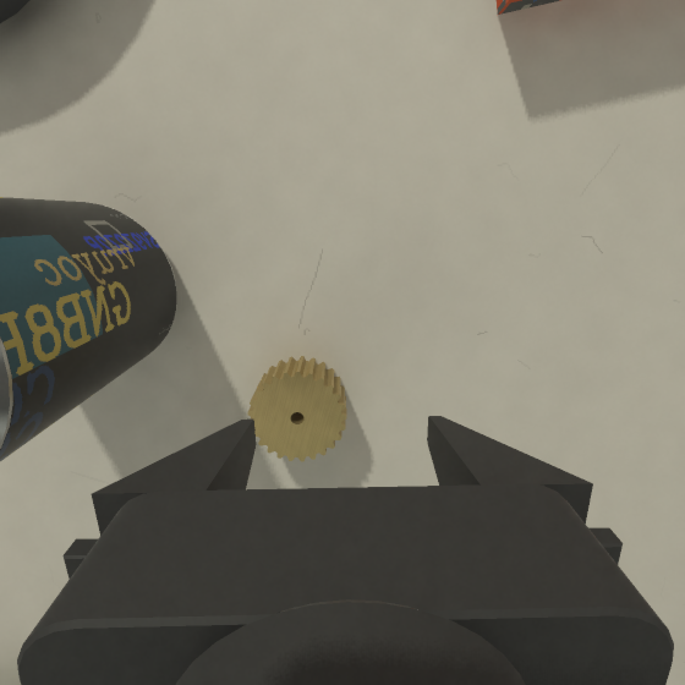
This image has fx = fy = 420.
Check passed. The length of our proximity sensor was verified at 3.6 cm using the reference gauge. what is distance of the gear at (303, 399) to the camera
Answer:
18.7 cm
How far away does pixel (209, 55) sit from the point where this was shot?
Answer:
16.8 cm
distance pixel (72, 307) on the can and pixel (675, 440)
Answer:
27.4 cm
